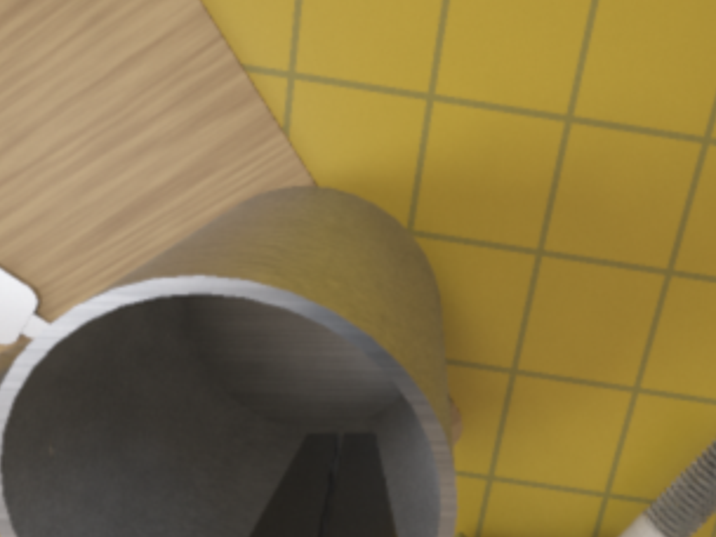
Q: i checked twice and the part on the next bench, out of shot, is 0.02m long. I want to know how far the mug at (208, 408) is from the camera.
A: Approx. 0.205m
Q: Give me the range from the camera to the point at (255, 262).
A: Approx. 0.115m
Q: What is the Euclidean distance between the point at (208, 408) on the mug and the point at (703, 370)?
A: Approx. 0.168m
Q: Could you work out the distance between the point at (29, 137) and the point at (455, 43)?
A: Approx. 0.137m
